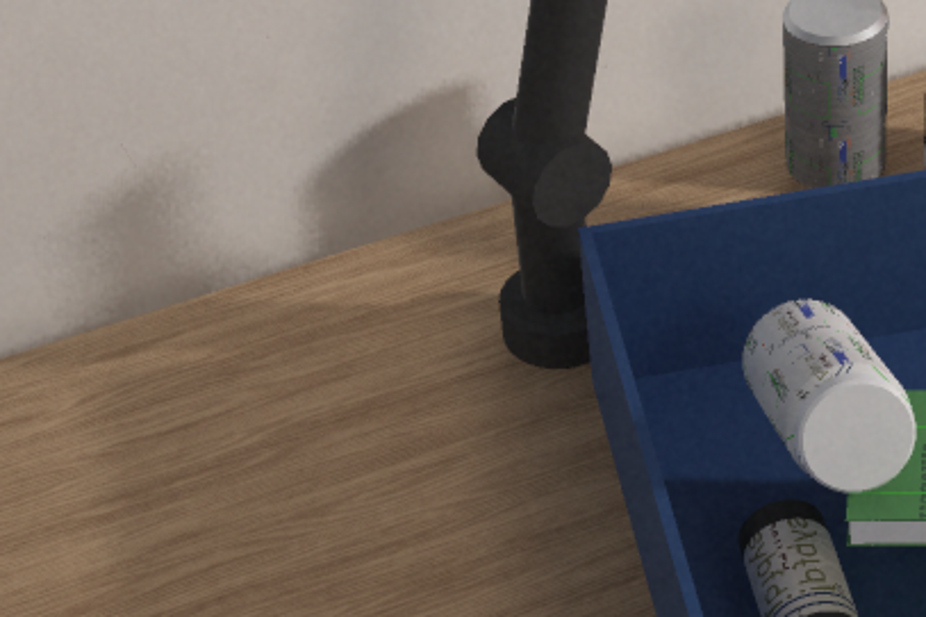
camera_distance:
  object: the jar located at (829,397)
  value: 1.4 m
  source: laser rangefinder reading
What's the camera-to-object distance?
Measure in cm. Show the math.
Depth = 140.0 cm, as given
So the depth is 140.0 cm.
